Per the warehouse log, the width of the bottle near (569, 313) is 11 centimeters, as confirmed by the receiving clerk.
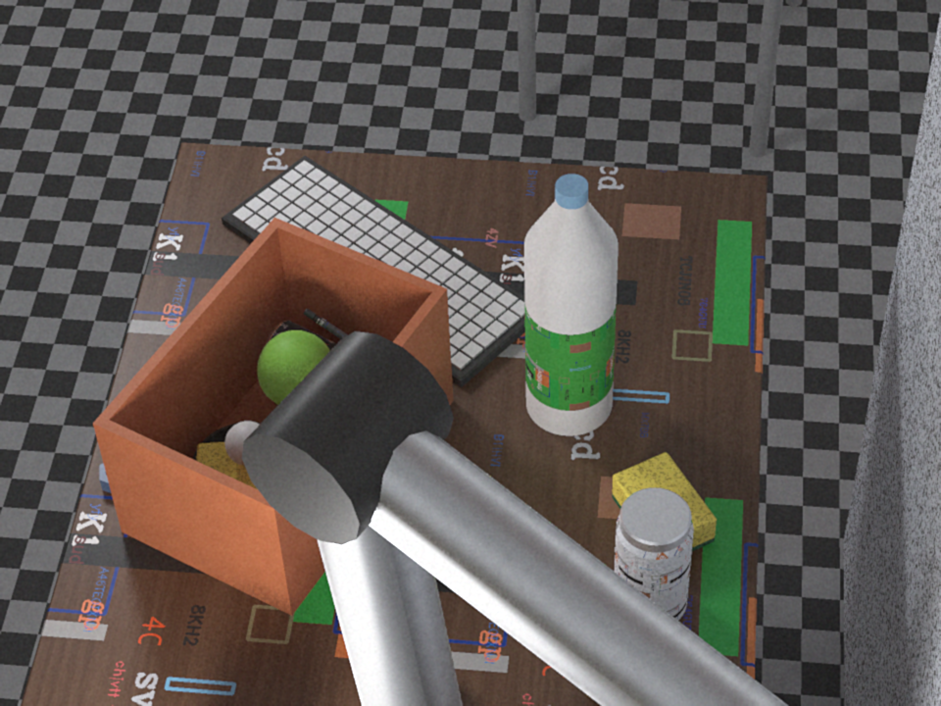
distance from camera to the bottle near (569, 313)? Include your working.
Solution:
True size = 11.0 cm, as given
Edge pixels: (524, 304), (616, 304)
Size in the image = 616 - 524 = 92 px
Focal length ≈ 2100 px
Depth = focal length × true size / size in the image = 2100 × 11.0 / 92 = 251.1 cm
